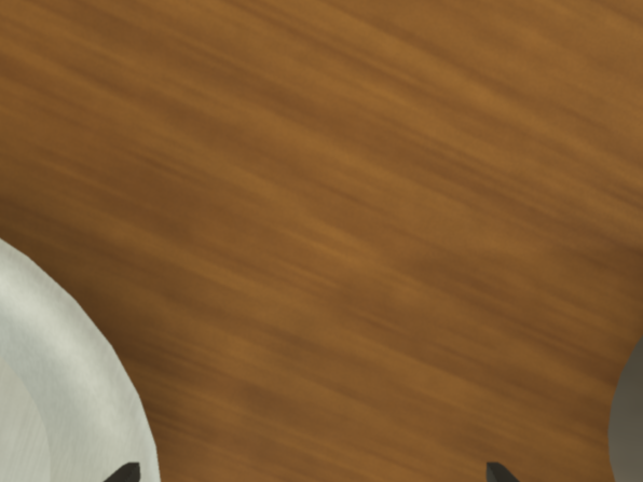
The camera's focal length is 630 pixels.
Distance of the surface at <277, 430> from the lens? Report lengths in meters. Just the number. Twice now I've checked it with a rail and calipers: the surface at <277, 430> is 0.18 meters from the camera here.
0.18
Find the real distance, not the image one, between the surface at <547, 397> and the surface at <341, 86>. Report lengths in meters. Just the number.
0.104
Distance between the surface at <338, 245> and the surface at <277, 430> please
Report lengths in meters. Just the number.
0.057
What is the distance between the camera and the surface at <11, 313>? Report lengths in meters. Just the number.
0.159
